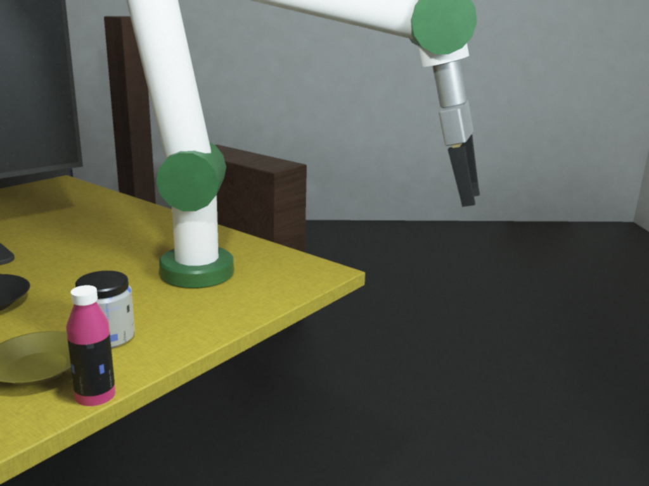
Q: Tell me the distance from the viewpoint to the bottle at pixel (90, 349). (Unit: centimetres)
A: Around 81.1 centimetres.
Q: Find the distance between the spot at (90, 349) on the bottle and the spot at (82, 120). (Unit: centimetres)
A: approx 316.4 centimetres
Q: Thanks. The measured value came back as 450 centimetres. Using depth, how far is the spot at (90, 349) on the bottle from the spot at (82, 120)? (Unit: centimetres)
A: Straight line: 450 centimetres.
